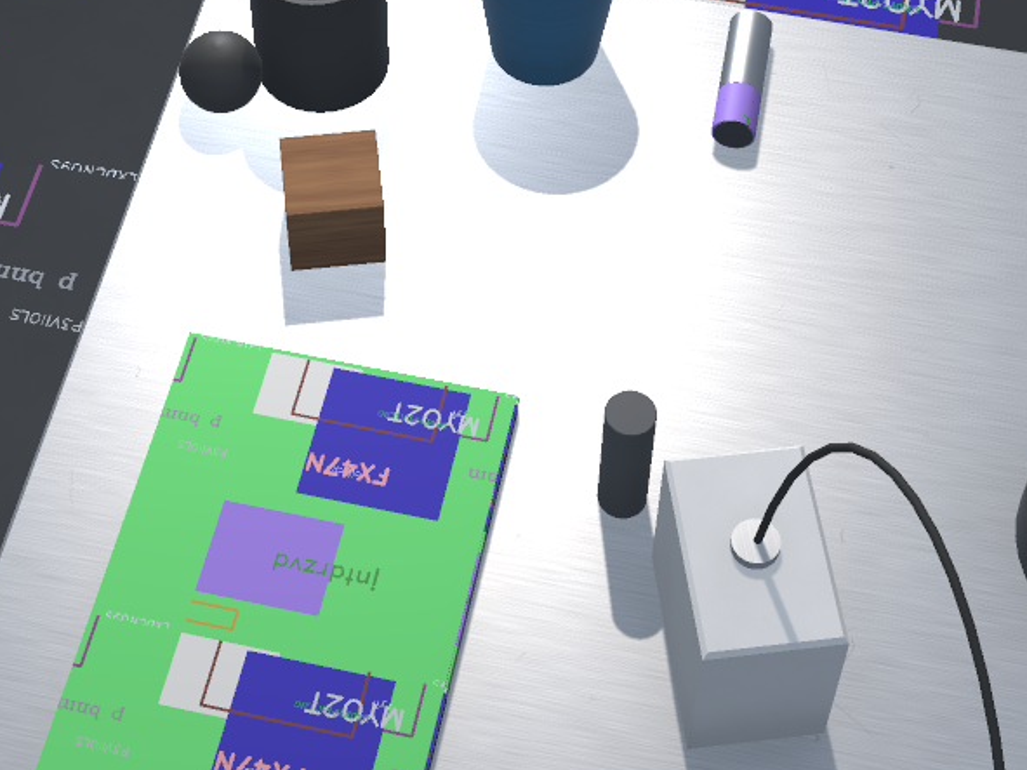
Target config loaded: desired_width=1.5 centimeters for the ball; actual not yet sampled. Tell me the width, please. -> About 3.8 centimeters
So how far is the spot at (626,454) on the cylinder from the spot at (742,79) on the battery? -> About 23.5 centimeters
